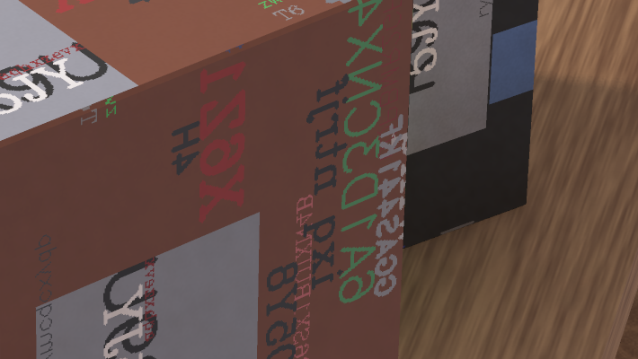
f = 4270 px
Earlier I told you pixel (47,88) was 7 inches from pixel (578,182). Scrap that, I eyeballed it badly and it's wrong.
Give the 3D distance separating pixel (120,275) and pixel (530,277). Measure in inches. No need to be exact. 10 inches
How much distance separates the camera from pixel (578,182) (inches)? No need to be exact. 41 inches
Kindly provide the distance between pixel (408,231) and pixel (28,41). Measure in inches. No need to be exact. 10 inches
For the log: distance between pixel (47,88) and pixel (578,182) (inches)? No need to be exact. 12 inches
